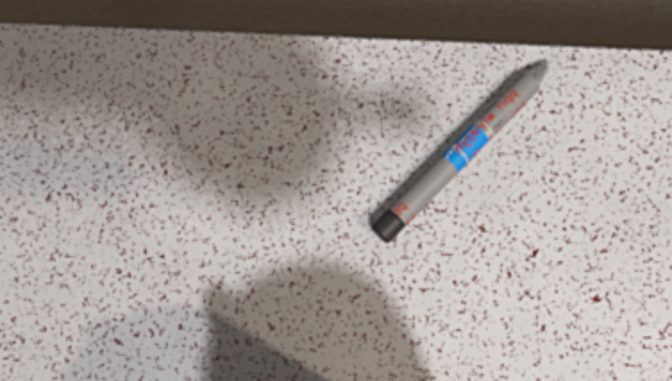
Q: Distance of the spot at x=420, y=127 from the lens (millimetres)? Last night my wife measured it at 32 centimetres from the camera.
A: 320 millimetres
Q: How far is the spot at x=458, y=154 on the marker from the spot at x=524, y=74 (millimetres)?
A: approximately 52 millimetres
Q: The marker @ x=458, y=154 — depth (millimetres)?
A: approximately 300 millimetres
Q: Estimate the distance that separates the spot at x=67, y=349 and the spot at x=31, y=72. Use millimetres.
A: approximately 148 millimetres
